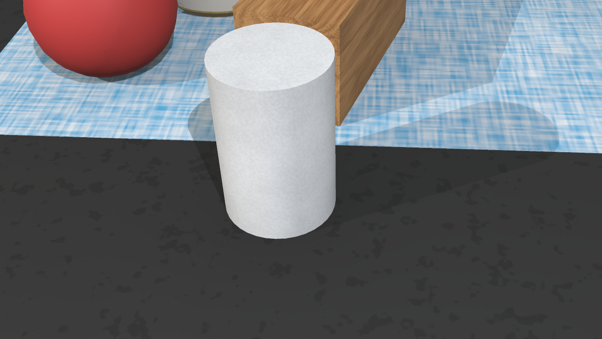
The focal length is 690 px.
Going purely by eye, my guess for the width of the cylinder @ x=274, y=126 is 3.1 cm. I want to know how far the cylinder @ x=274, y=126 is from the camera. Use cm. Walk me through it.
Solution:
Actual span ≈ 3.7 cm
Endpoints: (214, 131), (335, 130)
Apparent span = √((335 − 214)² + (131 − 130)²) = 121 px
Distance = focal length × actual span / apparent span = 690 × 3.7 / 121 = 21.1 cm
